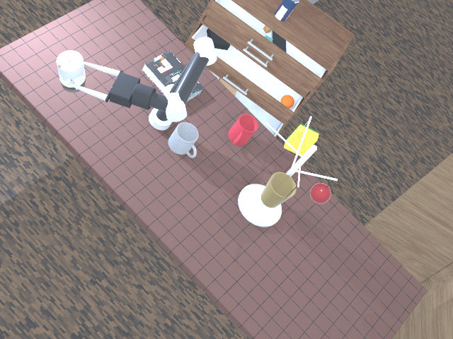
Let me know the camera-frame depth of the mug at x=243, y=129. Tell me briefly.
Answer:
It's about 2.68 meters away.
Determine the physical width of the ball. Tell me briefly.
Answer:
0.06 meters or so.
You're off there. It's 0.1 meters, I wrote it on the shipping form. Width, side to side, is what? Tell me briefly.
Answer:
0.1 meters wide.
